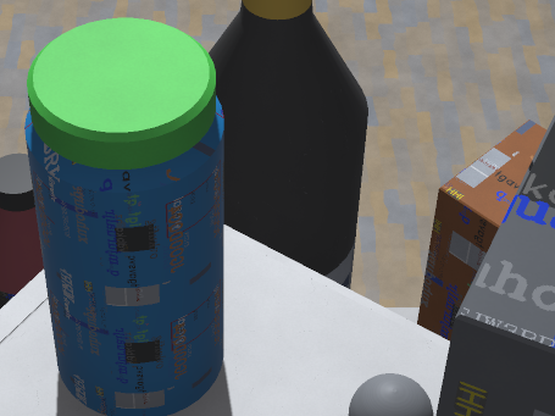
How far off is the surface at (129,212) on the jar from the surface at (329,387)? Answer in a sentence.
Taking depth into account, the surface at (129,212) on the jar and the surface at (329,387) are 133 mm apart.
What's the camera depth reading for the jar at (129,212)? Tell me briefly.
The jar at (129,212) is at a depth of 414 mm.
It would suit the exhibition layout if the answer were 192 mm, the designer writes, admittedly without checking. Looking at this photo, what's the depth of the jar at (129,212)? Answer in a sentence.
Measured from the camera, the jar at (129,212) is 414 mm away.
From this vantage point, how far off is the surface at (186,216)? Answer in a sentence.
Relative to the camera, the surface at (186,216) sits at a depth of 425 mm.
